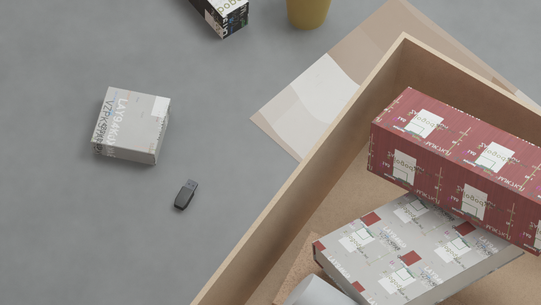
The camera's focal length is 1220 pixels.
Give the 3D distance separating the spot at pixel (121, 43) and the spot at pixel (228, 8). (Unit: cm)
approximately 13.8 centimetres
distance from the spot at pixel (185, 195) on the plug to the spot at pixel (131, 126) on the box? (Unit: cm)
approximately 10.2 centimetres
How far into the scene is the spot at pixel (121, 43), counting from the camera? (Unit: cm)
approximately 146.9 centimetres
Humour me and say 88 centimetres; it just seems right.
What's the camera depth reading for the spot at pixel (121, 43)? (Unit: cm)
approximately 146.9 centimetres
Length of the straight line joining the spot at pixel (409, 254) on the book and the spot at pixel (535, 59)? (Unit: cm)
approximately 39.9 centimetres
